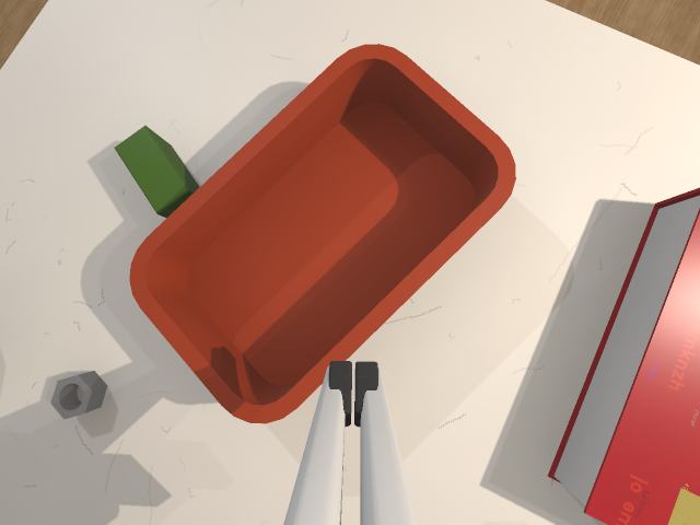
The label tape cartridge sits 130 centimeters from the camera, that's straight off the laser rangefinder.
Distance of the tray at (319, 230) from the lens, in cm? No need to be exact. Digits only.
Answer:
17
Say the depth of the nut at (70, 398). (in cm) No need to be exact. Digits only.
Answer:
17
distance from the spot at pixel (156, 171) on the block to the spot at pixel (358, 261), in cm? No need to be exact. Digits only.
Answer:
11
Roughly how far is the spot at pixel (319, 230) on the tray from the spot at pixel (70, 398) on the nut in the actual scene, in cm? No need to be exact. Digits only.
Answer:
15
